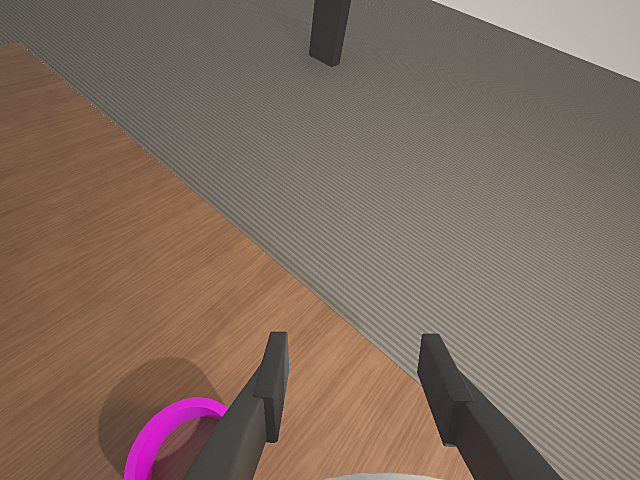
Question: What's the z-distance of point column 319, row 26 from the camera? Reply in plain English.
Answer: 215.8 centimeters or so.

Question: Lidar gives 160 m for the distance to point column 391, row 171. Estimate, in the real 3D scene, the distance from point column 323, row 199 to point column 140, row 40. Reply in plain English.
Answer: approx 180.6 centimeters

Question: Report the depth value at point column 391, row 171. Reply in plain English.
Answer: I think there's been a mix-up: it looks like 162.6 centimeters, not 160 m.

